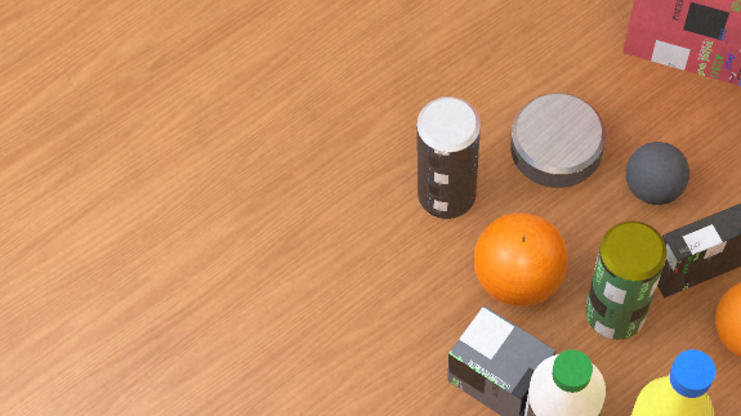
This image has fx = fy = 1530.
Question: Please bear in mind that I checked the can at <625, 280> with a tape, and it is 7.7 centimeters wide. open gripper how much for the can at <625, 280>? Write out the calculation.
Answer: True span ~ 7.7 cm (from the question)
Answer: 7.7 cm
